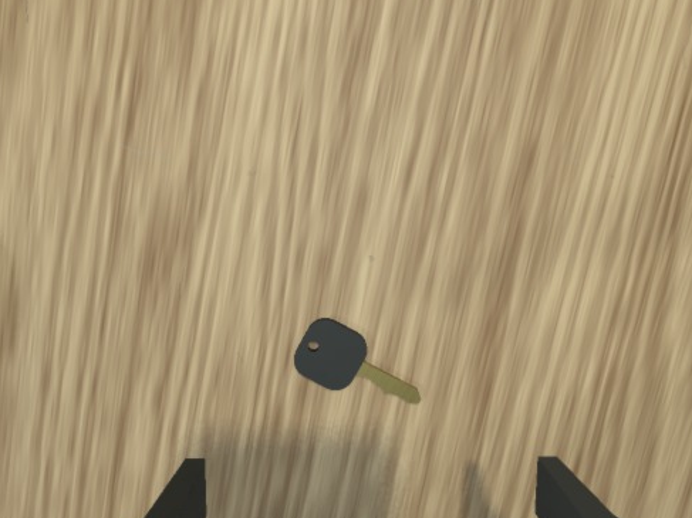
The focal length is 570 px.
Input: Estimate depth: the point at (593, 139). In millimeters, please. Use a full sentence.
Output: Along the camera's viewing axis, the point at (593, 139) is 202 mm out.
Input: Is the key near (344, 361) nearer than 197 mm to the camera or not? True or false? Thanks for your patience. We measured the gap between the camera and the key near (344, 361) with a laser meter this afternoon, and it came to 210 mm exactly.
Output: false
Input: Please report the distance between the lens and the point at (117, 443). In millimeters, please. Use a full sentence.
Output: Measured from the camera, the point at (117, 443) is 219 mm away.
